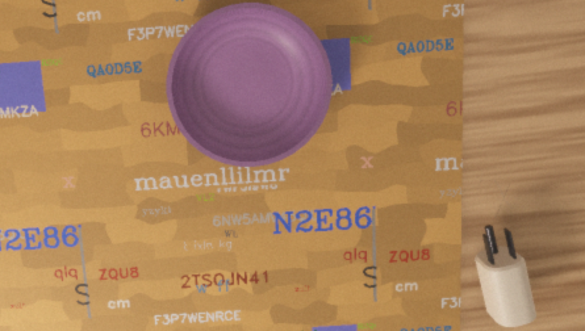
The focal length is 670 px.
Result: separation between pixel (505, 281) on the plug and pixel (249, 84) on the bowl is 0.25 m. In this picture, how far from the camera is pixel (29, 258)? The camera depth at pixel (29, 258) is 0.54 m.
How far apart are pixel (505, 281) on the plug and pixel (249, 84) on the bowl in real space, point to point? Going straight from pixel (505, 281) on the plug to pixel (249, 84) on the bowl covers 0.25 m.
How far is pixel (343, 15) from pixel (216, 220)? Between pixel (343, 15) and pixel (216, 220), the distance is 0.193 m.
